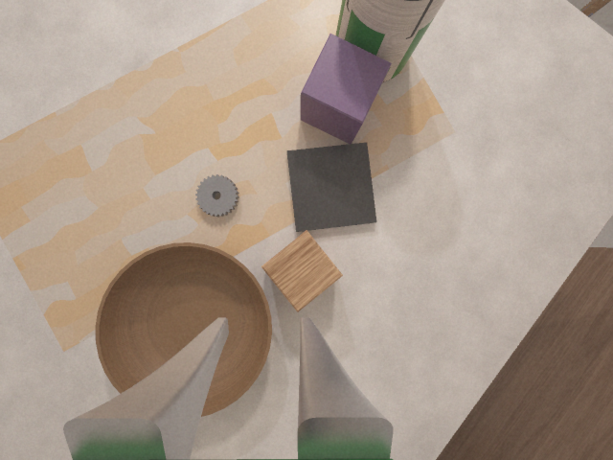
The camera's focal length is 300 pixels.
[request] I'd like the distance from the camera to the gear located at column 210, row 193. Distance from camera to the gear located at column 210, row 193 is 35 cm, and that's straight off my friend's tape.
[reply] 35 cm
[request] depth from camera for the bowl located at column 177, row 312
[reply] 35 cm
